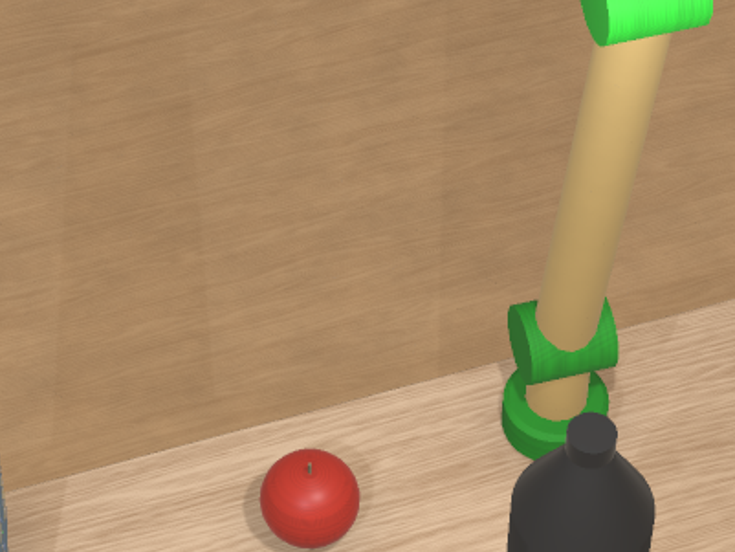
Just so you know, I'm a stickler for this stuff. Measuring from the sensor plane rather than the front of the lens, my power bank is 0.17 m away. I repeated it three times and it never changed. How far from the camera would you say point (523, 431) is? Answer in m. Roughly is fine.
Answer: 2.2 m
